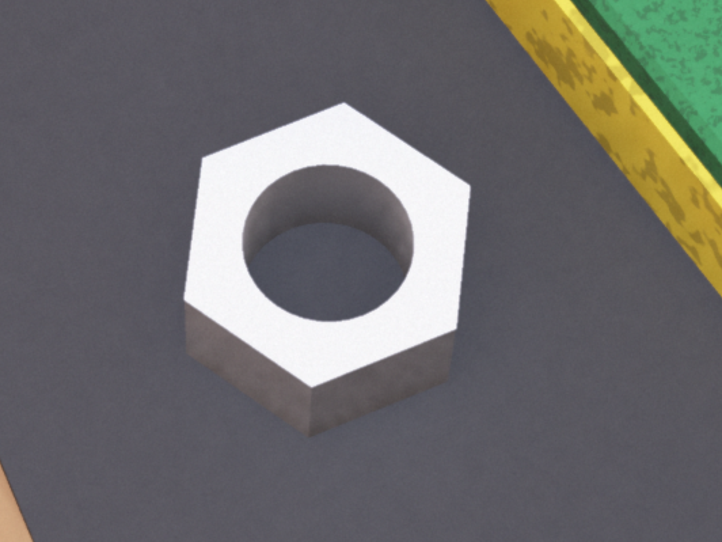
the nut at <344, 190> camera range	34.9cm.
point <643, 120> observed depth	34.5cm.
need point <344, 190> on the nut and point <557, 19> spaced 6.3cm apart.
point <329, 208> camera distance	35.3cm.
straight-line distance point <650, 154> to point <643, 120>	0.5cm.
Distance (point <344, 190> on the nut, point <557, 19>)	2.7cm.
